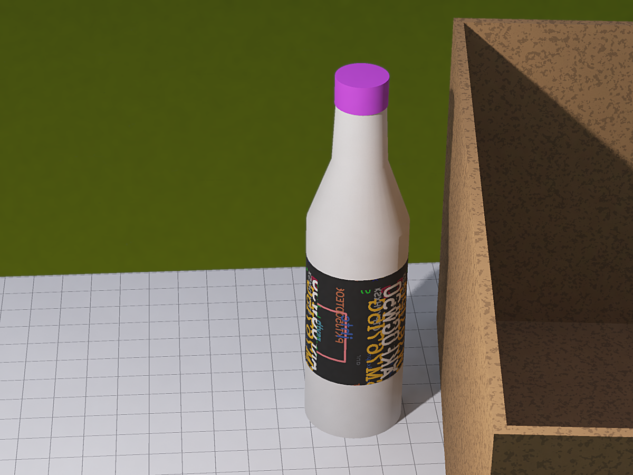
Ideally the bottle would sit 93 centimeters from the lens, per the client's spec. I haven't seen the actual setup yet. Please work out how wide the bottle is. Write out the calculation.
Depth ≈ 104.2 cm
Endpoints: (306, 249), (407, 251)
Apparent span = √((407 - 306)² + (251 - 249)²) = 101 px
Focal length ≈ 1800 px
Physical span = depth × apparent span / focal length = 104.2 × 101 / 1800 = 5.8 cm
